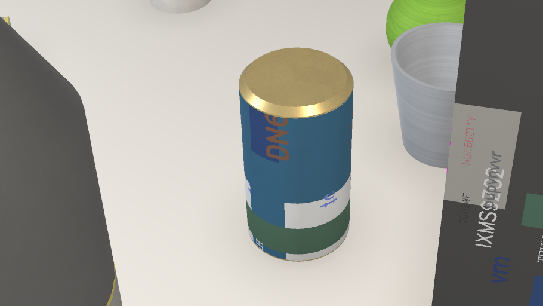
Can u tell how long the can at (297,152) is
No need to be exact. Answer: roughly 13 centimeters
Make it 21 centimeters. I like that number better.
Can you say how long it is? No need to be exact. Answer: roughly 13 centimeters
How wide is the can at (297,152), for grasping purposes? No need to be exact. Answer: roughly 6 centimeters
